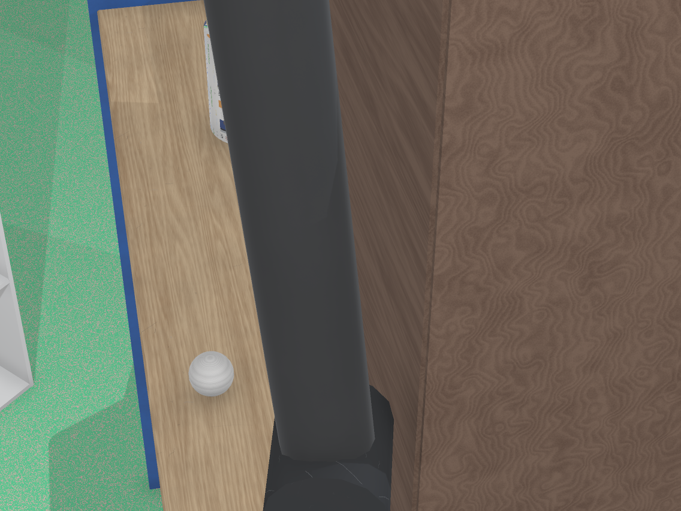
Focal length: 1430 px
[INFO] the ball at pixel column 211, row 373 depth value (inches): 48.9
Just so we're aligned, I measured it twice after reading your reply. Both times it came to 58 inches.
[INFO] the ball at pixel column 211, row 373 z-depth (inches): 58
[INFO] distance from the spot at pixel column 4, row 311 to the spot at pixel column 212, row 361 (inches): 58.7
